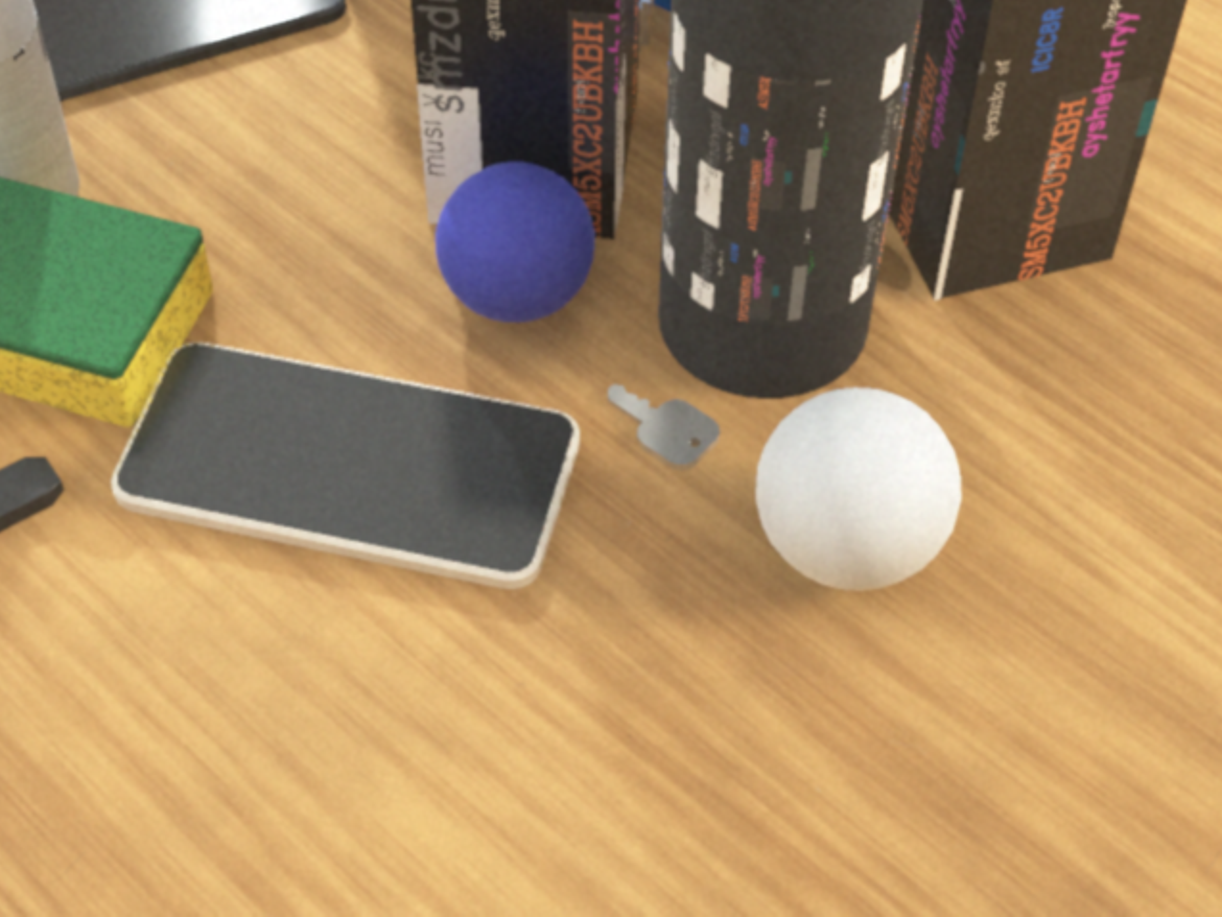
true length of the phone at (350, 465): 150 mm
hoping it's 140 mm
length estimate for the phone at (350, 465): 150 mm
